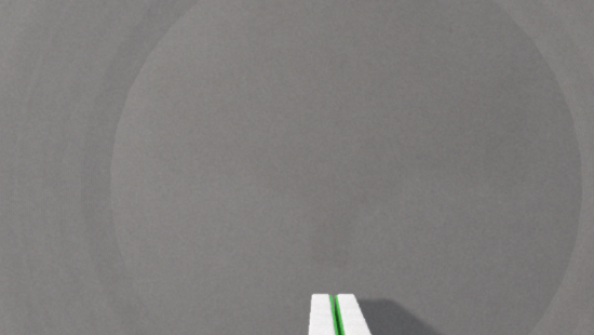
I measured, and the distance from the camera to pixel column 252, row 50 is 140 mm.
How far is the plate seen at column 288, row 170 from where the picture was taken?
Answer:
138 mm from the camera.
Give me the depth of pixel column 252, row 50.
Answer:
Based on your figure, 140 mm.
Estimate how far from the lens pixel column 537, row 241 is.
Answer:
The camera is 135 mm from pixel column 537, row 241.
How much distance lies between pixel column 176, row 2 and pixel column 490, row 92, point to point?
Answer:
117 mm
